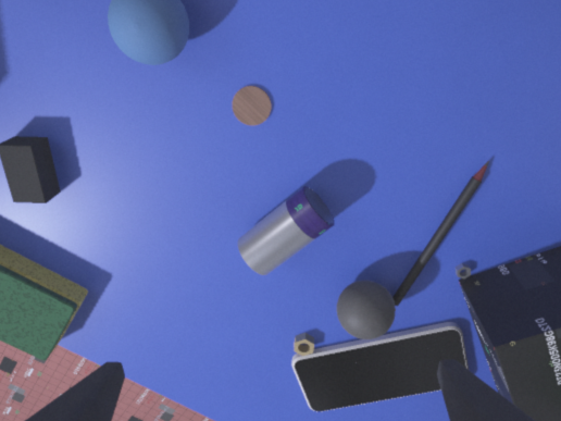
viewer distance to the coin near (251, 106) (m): 0.277
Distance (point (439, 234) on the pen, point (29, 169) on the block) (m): 0.28
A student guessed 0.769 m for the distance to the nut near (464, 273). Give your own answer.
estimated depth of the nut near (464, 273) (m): 0.322
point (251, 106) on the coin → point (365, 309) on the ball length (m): 0.157
